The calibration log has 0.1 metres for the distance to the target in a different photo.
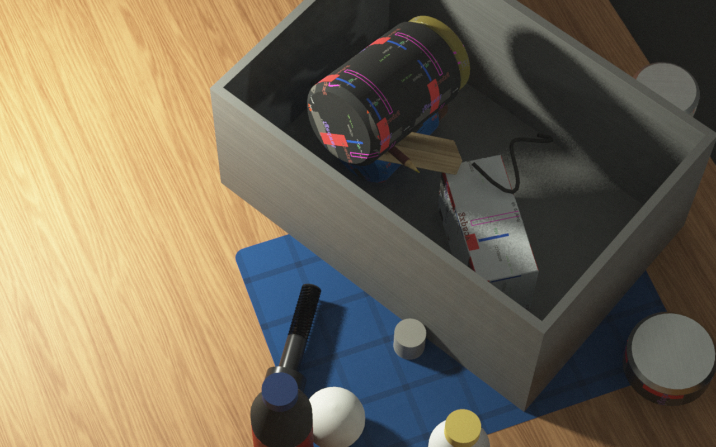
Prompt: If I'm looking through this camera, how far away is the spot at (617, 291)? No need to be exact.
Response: 1.6 metres

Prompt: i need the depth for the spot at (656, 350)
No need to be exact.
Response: 1.5 metres

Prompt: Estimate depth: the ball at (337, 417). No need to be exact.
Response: 1.5 metres

